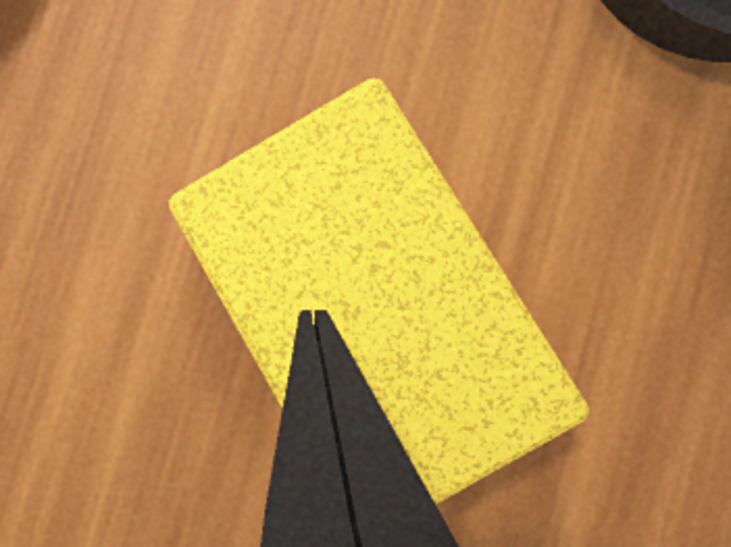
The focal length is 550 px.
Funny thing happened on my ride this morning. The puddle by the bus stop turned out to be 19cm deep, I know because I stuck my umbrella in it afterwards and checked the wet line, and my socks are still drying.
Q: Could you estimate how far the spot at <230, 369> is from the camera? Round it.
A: 17cm.
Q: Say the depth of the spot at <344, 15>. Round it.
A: 18cm.
